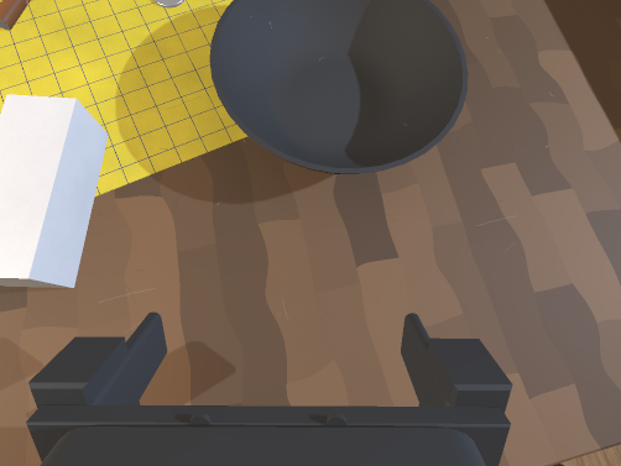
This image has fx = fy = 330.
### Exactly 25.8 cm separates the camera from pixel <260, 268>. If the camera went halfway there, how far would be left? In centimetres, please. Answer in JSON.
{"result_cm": 12.9}

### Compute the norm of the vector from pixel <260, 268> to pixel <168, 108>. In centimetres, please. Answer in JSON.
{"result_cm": 16.6}

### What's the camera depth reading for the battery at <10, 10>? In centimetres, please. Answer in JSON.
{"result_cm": 29.6}

